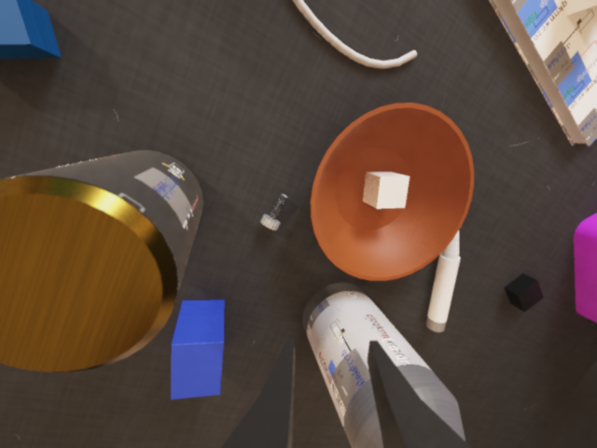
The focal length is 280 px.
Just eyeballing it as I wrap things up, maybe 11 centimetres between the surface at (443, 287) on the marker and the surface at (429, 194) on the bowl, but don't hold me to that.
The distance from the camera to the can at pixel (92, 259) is 8.2 centimetres.
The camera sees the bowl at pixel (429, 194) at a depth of 23.2 centimetres.
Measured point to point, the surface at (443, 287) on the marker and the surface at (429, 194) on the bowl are 9.4 centimetres apart.
